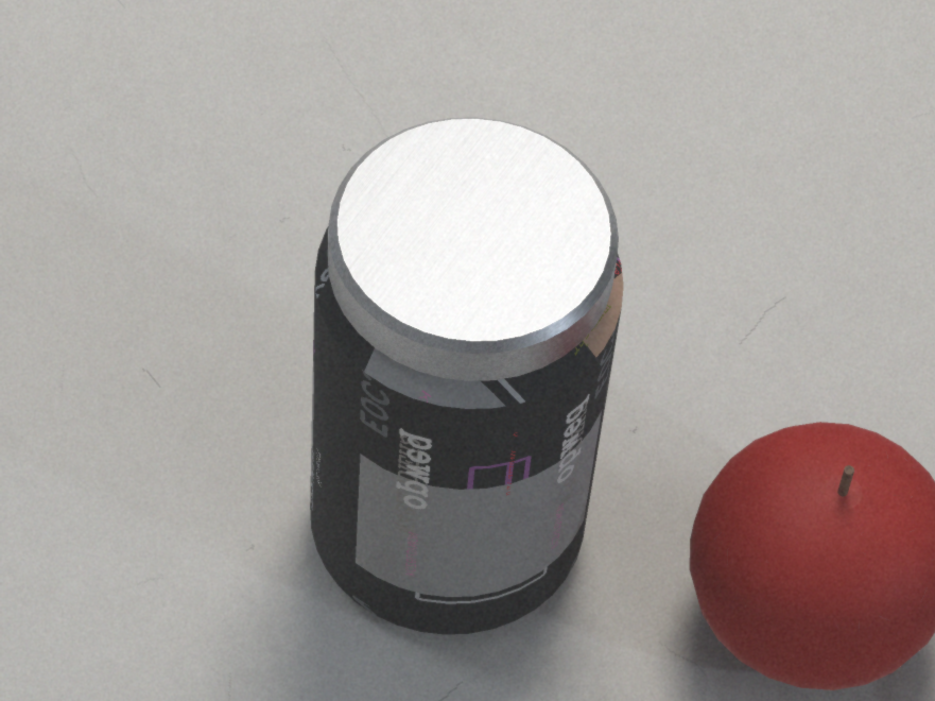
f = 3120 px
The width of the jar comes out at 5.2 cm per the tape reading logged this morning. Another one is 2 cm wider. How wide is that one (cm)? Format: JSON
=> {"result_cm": 7.2}
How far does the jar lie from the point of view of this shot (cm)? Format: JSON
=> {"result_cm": 51.8}
